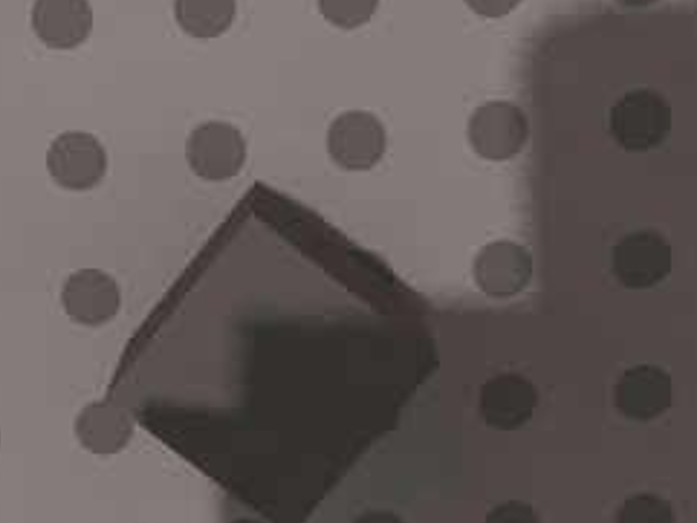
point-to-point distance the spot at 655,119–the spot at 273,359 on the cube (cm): 7.2
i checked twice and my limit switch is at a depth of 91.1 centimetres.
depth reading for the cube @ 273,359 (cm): 19.9
